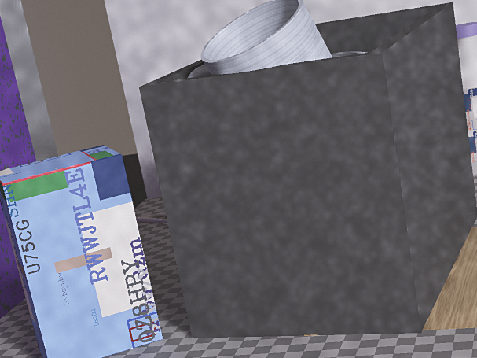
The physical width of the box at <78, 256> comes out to 4 in.
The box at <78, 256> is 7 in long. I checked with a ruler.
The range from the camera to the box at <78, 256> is 33 in.
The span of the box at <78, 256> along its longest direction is 7 in.
